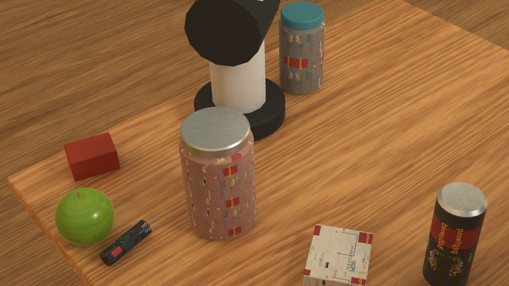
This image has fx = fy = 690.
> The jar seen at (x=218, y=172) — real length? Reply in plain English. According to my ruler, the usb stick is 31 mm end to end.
Approximately 169 mm.
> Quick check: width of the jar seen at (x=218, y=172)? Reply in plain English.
It's about 87 mm across.
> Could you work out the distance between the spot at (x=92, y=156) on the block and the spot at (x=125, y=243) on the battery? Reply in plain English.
It's about 160 mm.
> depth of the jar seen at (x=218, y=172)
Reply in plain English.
Approximately 797 mm.
